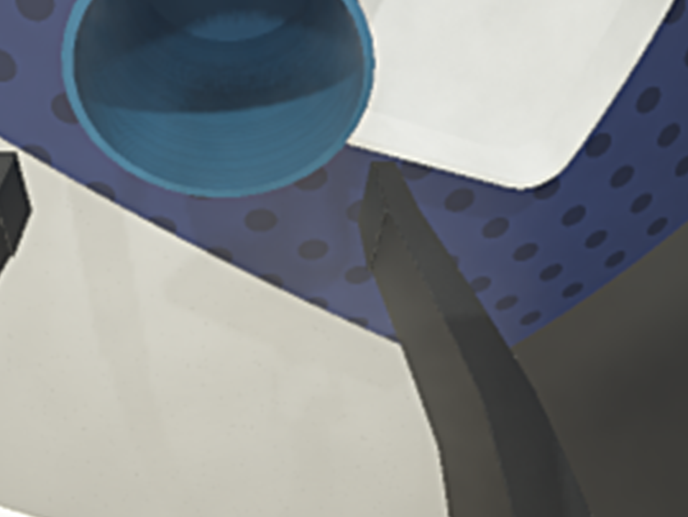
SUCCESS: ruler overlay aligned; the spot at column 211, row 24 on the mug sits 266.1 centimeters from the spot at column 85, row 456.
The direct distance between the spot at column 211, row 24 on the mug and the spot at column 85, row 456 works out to 266.1 centimeters.
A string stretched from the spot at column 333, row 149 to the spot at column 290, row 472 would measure 270 centimeters.
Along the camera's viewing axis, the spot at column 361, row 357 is 179.1 centimeters out.
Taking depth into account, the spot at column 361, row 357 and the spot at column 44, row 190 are 109.5 centimeters apart.
